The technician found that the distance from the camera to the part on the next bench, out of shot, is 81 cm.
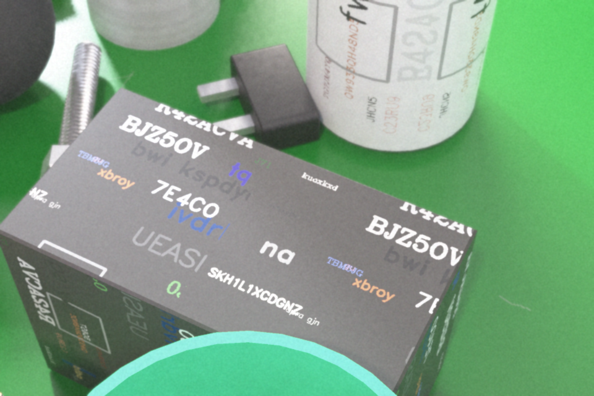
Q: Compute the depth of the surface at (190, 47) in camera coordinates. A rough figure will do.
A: About 44 cm
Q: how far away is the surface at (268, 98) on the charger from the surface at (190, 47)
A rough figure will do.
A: About 6 cm
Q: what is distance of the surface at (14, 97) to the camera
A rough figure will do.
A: About 40 cm
